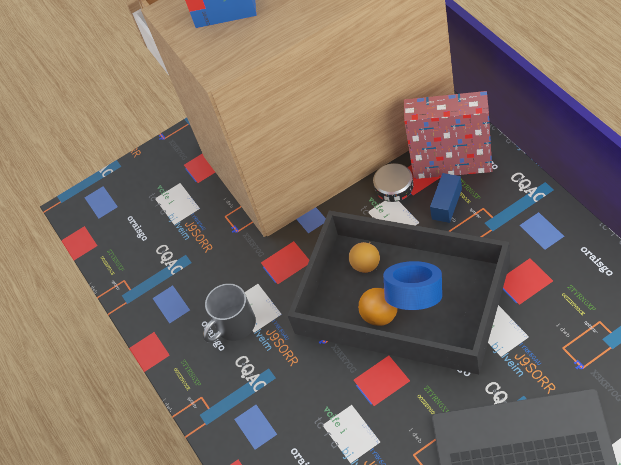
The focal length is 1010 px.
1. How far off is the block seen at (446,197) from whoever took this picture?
About 2.12 meters.
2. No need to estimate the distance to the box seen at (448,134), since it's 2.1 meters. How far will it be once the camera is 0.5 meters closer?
1.6 meters.
